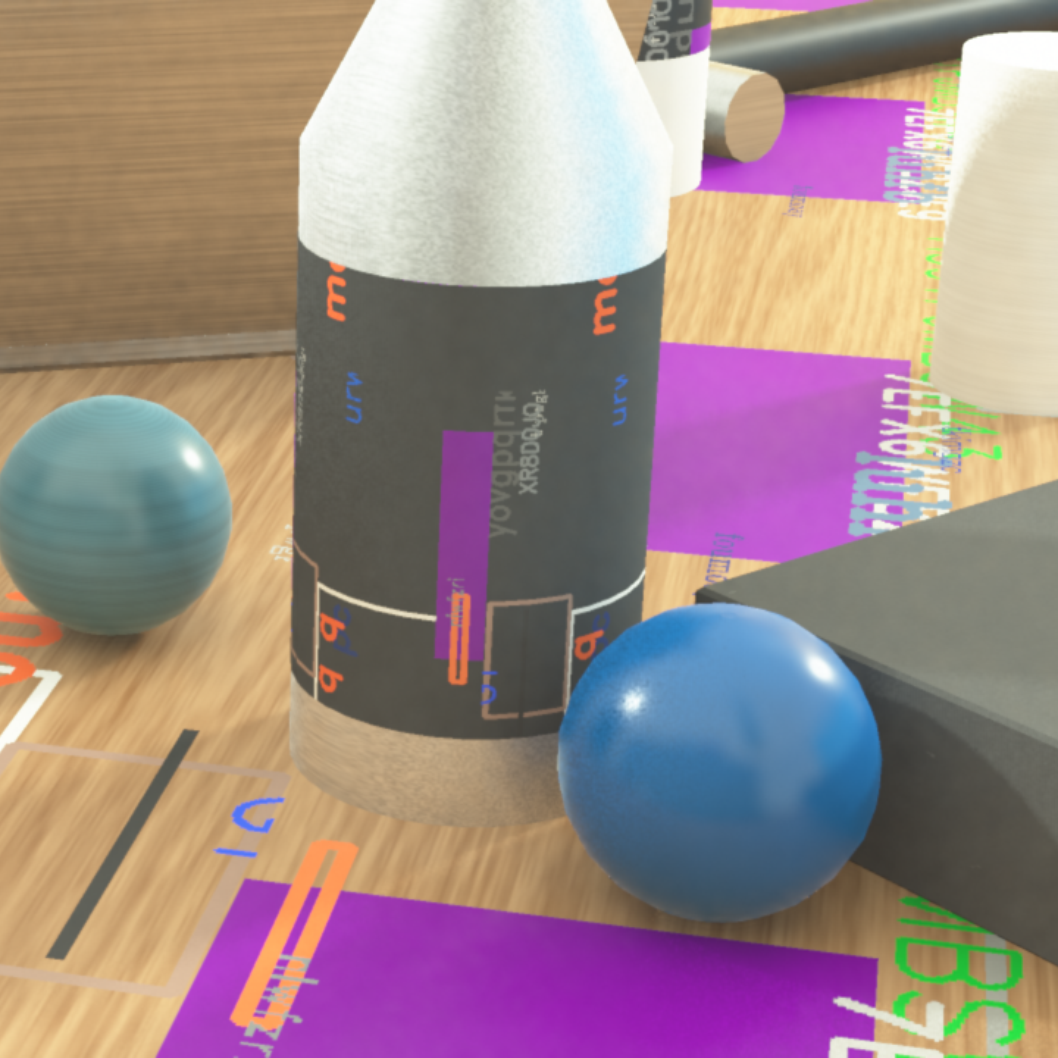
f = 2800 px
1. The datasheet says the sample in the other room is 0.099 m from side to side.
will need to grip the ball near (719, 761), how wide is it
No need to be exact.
about 0.04 m
